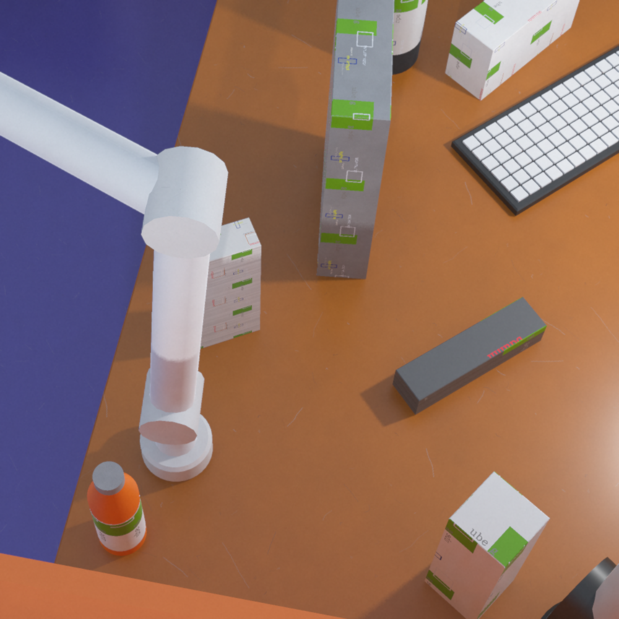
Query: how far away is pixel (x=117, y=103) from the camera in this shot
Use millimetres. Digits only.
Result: 2665
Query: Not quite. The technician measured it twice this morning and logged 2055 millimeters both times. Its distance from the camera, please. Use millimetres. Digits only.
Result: 2055
